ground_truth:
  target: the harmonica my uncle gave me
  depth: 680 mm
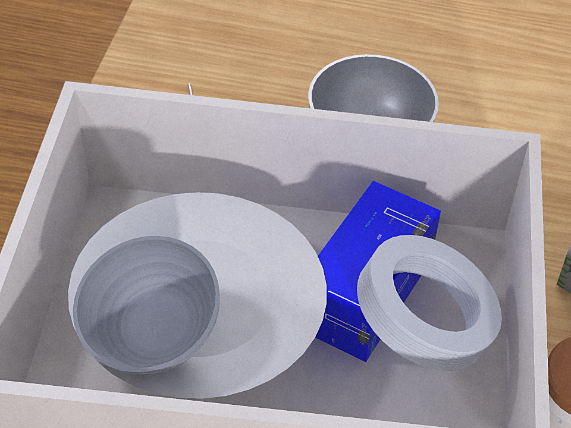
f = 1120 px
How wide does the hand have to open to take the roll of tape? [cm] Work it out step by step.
Depth ≈ 84.2 cm
Endpoints: (372, 256), (485, 350)
Apparent size = √((485 − 372)² + (350 − 256)²) = 147 px
True size = depth × apparent size / focal length = 84.2 × 147 / 1120 = 11.1 cm
